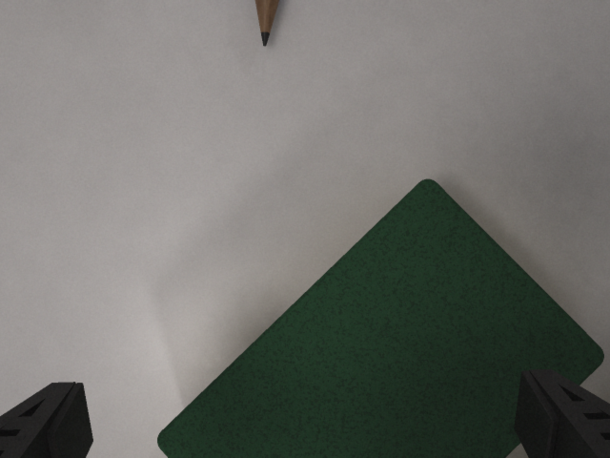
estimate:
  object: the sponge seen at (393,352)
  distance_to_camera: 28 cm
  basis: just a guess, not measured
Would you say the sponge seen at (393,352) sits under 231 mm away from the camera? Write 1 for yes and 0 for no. 1
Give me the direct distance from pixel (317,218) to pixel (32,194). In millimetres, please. Estimated: 105 mm.
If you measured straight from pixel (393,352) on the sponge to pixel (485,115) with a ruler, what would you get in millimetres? Around 93 mm.
